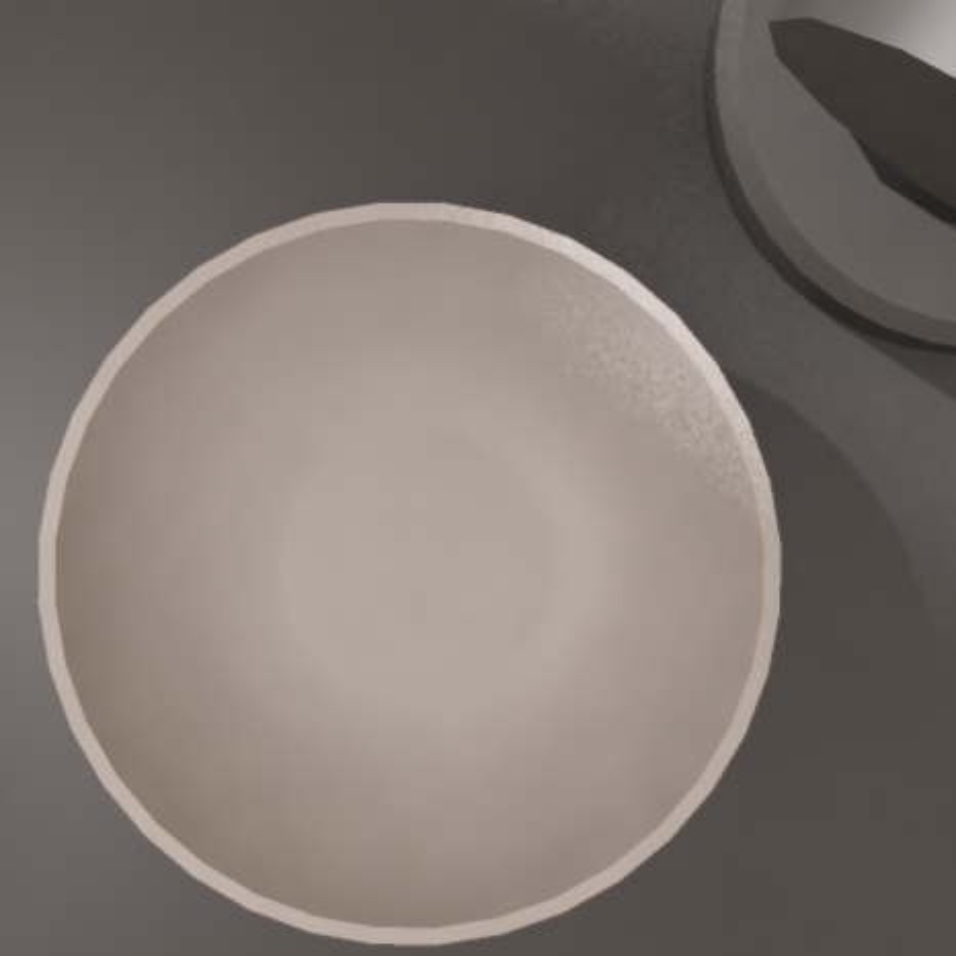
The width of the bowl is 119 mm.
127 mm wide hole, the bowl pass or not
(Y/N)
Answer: Y
